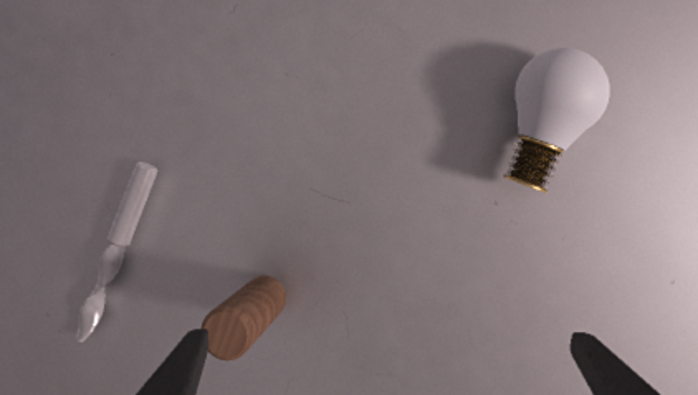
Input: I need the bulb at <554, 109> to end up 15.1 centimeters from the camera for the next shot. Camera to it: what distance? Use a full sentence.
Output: Measured from the camera, the bulb at <554, 109> is 20.3 centimeters away.
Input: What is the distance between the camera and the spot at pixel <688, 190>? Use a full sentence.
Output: The camera is separated from the spot at pixel <688, 190> by 22.8 centimeters.
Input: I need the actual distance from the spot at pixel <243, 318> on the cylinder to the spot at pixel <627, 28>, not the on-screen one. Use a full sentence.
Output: Measured in 3D, the distance from the spot at pixel <243, 318> on the cylinder to the spot at pixel <627, 28> is 17.9 centimeters.
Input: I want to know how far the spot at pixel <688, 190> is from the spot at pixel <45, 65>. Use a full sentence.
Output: Going straight from the spot at pixel <688, 190> to the spot at pixel <45, 65> covers 27.4 centimeters.
